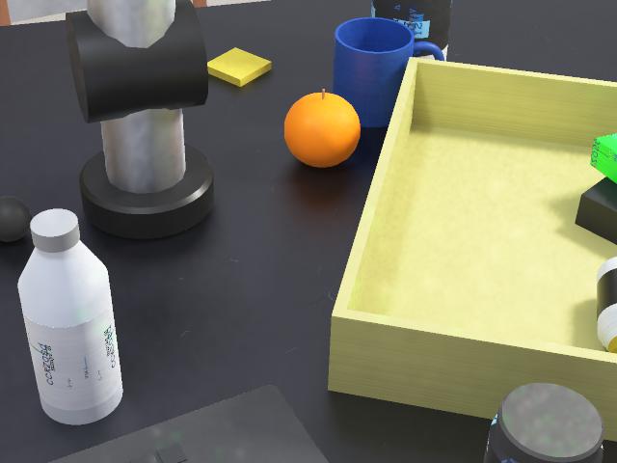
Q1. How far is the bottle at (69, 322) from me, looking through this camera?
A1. 663 millimetres

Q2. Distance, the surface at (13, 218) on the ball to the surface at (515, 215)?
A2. 449 millimetres

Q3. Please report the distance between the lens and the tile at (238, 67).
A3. 1132 millimetres

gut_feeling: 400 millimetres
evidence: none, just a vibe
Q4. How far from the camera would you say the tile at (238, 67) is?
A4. 1132 millimetres

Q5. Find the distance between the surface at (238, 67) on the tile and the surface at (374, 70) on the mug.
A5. 189 millimetres

